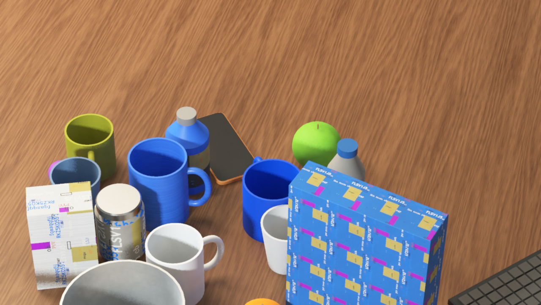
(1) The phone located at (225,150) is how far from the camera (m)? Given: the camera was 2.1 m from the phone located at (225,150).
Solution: 2.1 m
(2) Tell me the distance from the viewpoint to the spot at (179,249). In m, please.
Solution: about 1.91 m
